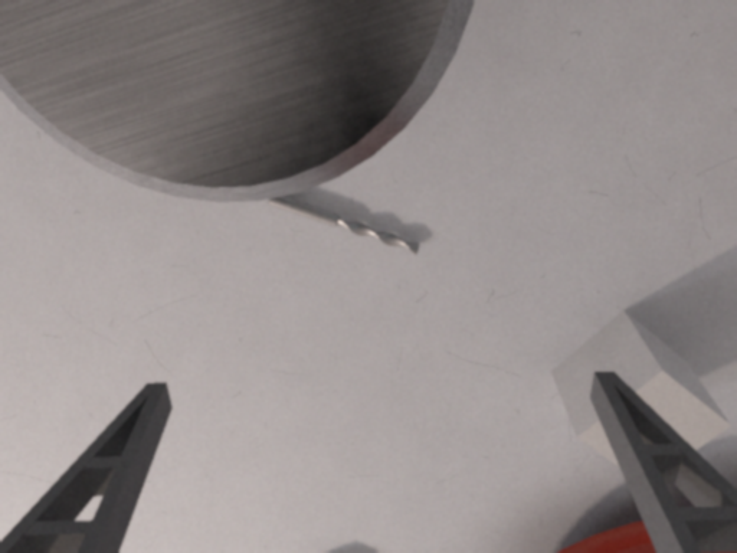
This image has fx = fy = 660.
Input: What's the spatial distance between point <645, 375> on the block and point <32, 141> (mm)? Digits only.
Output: 209
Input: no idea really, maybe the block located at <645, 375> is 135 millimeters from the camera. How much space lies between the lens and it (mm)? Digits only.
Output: 213
